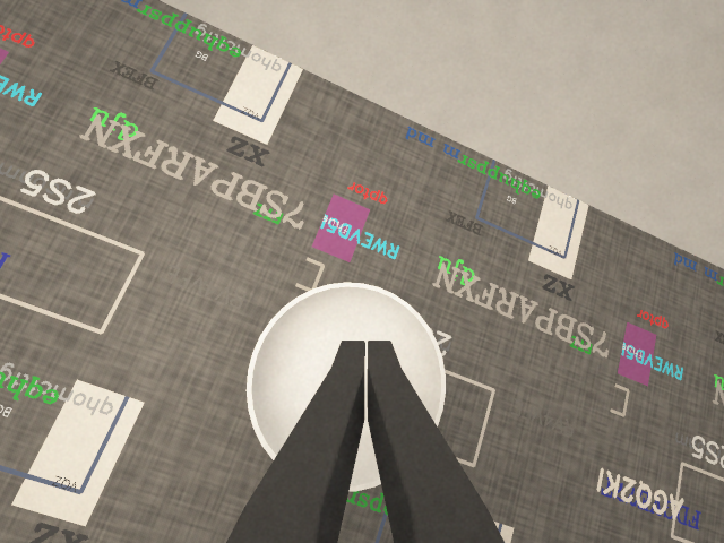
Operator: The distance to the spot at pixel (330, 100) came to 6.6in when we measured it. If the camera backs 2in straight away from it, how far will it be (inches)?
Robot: 8.6
